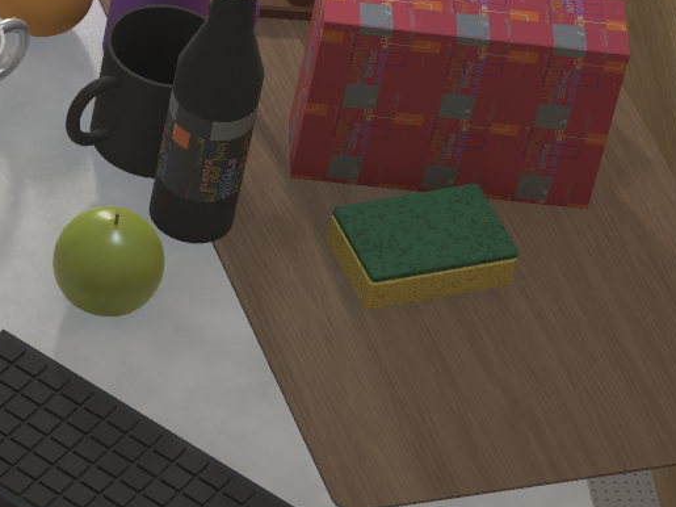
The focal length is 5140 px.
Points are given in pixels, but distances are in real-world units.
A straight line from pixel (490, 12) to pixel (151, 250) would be 1 ft long.
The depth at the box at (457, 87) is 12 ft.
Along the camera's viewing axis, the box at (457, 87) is 12 ft out.
